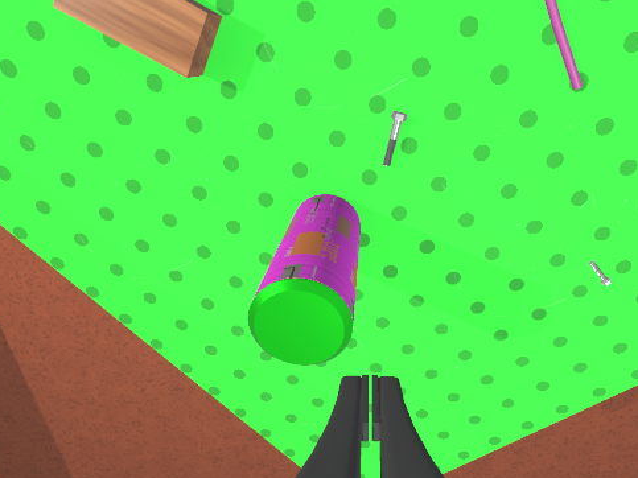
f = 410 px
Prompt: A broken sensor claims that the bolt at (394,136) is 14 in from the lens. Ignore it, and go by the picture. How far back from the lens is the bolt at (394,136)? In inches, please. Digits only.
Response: 11

